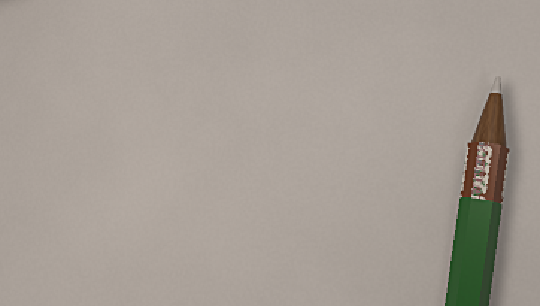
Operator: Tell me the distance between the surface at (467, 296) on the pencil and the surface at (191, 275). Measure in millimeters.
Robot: 67 mm
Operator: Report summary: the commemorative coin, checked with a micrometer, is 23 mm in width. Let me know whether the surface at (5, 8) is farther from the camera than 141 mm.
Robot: Yes
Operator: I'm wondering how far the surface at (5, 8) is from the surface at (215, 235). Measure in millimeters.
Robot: 91 mm
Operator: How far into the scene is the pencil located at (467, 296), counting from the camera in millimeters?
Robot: 146 mm
